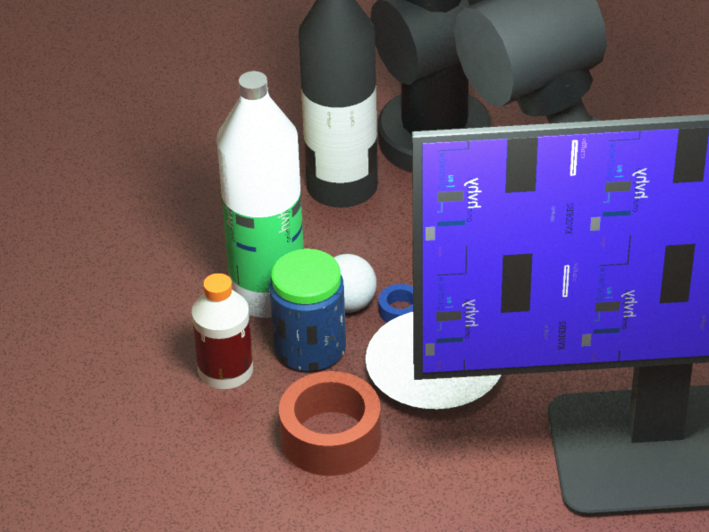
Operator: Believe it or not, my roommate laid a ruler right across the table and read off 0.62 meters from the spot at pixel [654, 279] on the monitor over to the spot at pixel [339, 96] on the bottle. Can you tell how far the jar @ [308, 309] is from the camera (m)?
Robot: About 2.68 meters.
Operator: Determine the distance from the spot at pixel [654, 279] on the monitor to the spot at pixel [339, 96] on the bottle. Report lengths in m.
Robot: 0.62 meters.
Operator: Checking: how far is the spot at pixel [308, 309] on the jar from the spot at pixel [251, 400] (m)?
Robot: About 0.15 meters.
